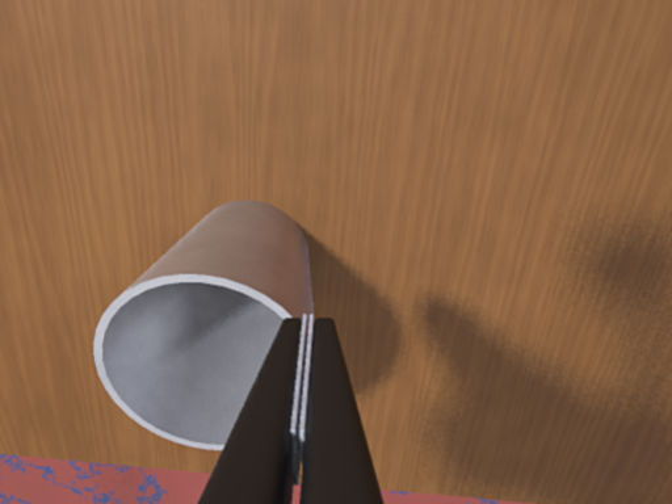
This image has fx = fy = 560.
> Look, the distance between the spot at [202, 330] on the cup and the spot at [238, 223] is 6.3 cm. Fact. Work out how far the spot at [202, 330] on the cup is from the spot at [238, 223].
6.3 cm
